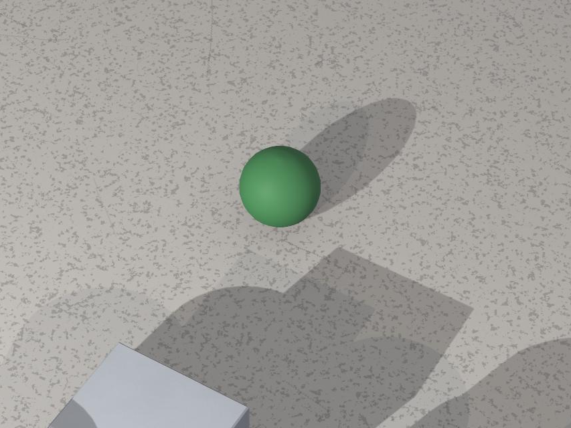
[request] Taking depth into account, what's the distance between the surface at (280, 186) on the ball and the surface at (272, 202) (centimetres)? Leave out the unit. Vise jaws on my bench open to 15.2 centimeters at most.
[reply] 0.9
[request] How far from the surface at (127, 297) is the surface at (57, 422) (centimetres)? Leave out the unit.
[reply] 14.2
